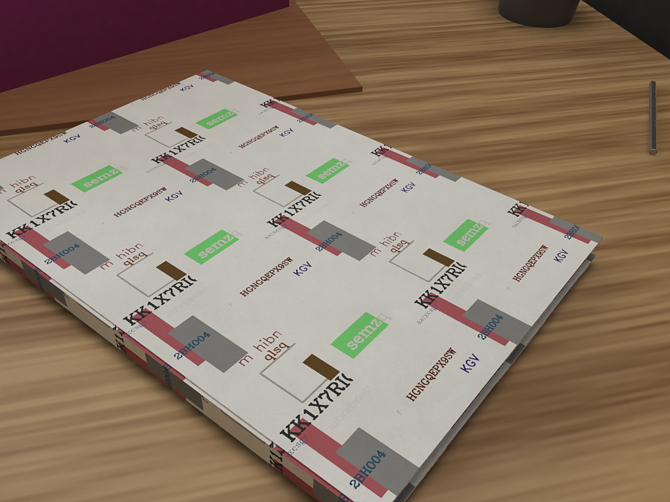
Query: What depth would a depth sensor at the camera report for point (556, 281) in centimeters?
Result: 23.3 cm
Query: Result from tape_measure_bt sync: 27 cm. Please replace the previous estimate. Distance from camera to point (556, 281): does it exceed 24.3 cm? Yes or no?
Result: Yes
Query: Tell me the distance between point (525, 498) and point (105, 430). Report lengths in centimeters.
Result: 14 cm
